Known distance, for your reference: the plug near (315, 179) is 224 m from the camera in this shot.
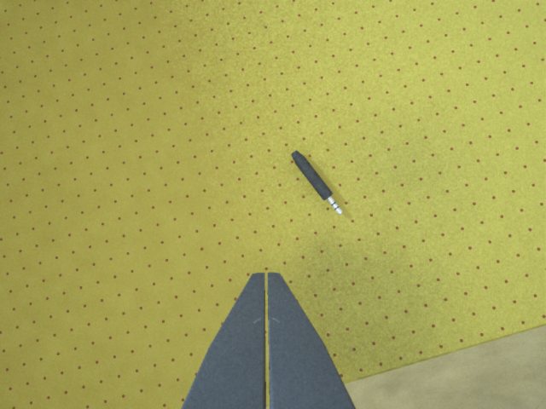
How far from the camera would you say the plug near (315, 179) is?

About 224 millimetres, going by the photo. Is 224 m a typo?

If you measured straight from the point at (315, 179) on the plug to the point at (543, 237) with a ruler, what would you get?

Approximately 151 millimetres.

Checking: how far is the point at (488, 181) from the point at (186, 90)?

It's about 222 millimetres.

